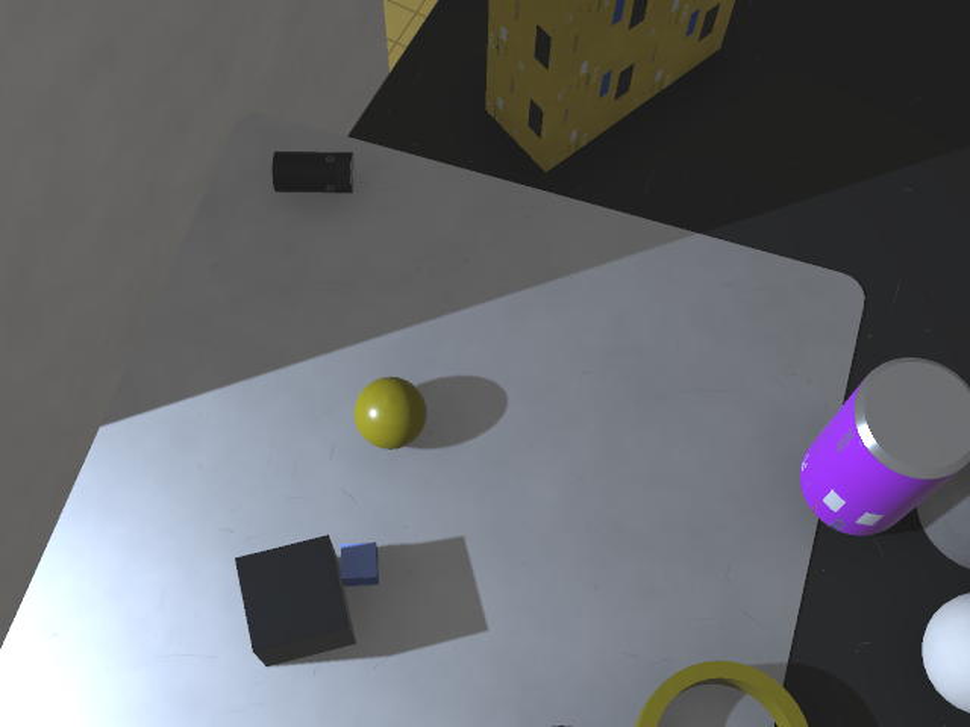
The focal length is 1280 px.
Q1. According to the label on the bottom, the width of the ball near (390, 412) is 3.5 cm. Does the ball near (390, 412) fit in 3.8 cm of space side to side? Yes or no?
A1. yes

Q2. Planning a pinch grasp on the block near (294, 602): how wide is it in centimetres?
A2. 4.5 cm

